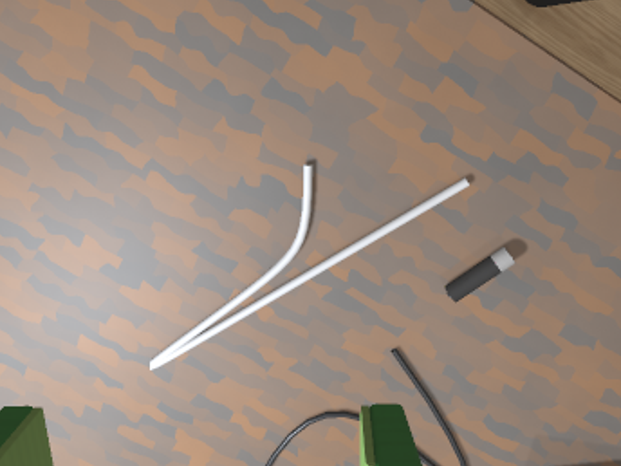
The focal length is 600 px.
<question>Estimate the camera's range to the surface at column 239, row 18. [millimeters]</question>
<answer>roughly 382 millimeters</answer>
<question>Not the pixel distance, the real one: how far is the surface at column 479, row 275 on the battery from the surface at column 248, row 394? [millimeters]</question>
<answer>roughly 200 millimeters</answer>
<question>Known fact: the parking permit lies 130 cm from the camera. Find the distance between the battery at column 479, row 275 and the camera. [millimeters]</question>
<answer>roughly 409 millimeters</answer>
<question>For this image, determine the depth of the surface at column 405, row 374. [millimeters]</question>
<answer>roughly 452 millimeters</answer>
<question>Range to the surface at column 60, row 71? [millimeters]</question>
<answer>roughly 398 millimeters</answer>
